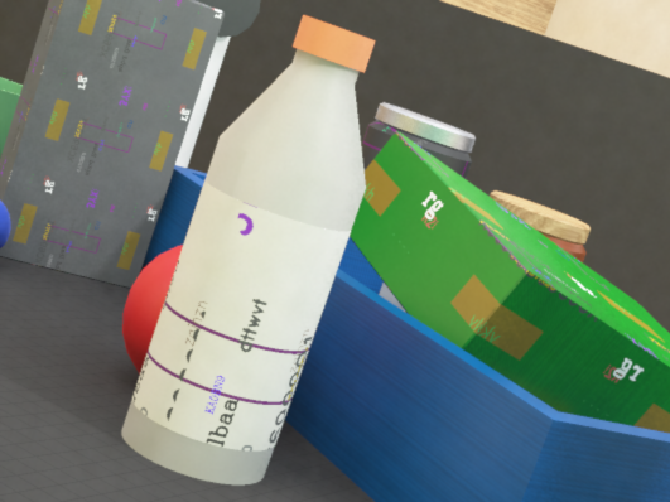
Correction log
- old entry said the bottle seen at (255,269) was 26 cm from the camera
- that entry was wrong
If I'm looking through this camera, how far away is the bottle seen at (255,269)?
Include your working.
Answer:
Real size ≈ 18.4 cm
Endpoints: (188, 474), (337, 26)
Size in the image = √((337 − 188)² + (474 − 26)²) = 472 px
Focal length ≈ 1370 px
Depth = focal length × real size ÷ size in the image = 1370 × 18.4 ÷ 472 = 53.4 cm
